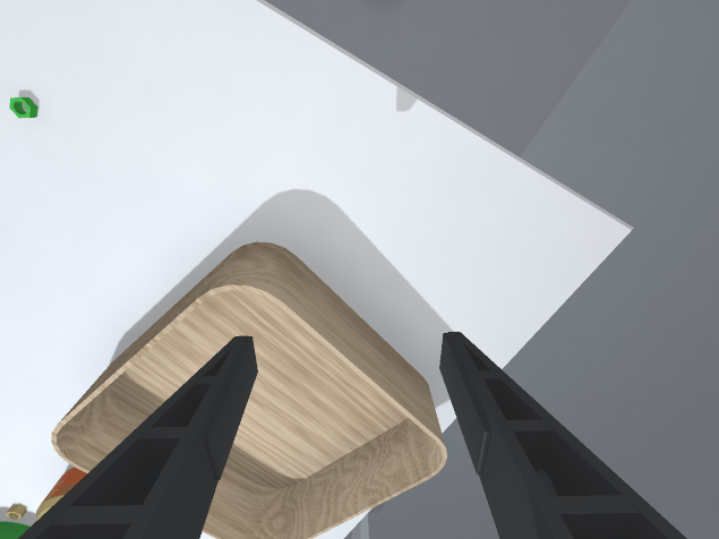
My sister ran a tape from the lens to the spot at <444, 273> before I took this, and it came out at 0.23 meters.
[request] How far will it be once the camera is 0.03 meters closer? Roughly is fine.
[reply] Going by the figure you gave, it's 0.2 meters.
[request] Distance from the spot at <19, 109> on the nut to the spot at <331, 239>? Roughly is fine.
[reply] I get 0.18 meters.
